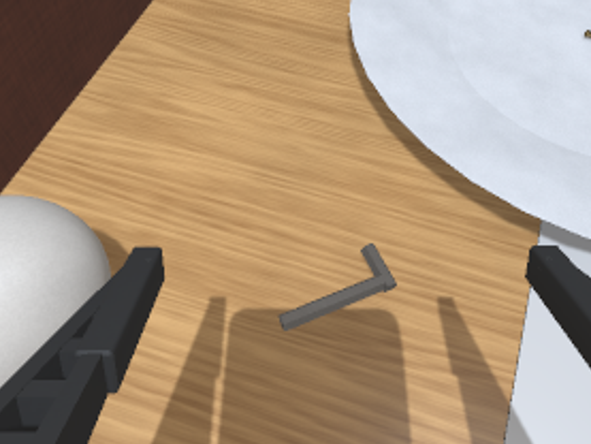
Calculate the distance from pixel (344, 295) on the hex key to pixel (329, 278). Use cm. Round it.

1cm

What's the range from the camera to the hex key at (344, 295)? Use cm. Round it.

19cm

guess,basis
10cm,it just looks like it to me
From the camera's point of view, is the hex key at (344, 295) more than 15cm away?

yes

